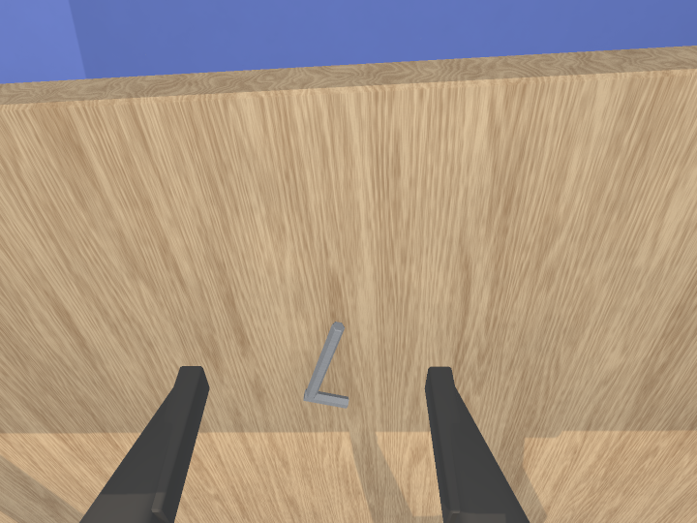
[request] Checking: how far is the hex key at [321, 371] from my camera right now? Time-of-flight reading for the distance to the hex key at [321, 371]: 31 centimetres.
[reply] 31 centimetres
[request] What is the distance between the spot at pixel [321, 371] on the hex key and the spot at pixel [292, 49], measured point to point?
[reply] 78.6 centimetres
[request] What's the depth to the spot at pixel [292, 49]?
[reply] 92.2 centimetres
